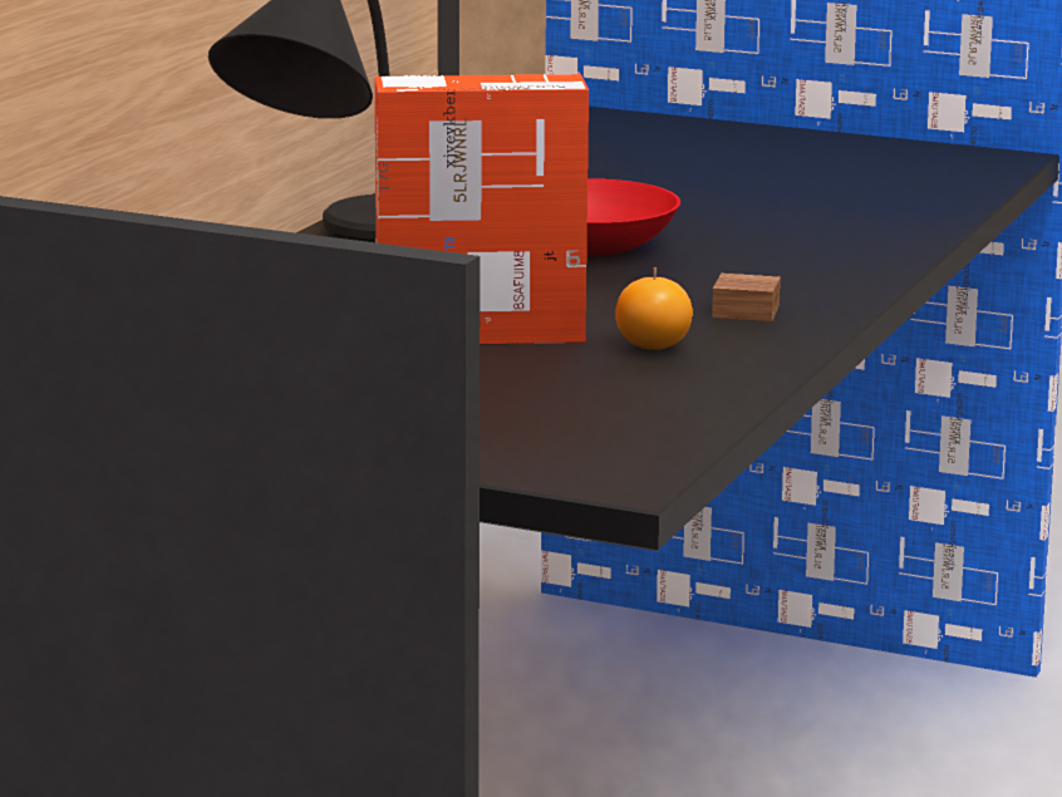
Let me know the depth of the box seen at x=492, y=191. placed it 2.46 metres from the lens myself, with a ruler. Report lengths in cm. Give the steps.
Distance ≈ 246.0 cm (given)
There's nothing to calculate: the depth is 246.0 cm.
